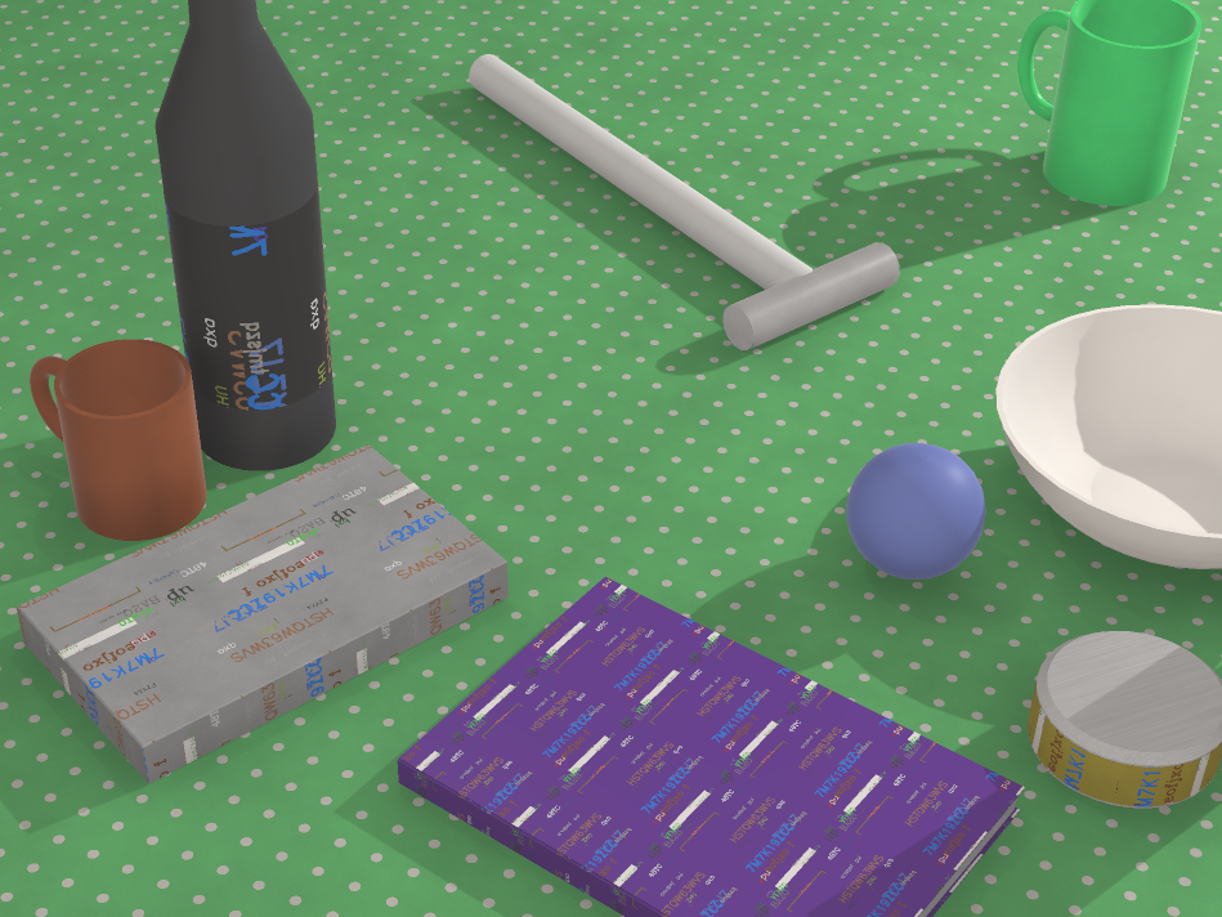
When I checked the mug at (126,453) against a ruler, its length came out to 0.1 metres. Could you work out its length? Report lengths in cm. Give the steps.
Real size ≈ 10.0 cm (as stated)
There's nothing to calculate: the length is 10.0 cm.
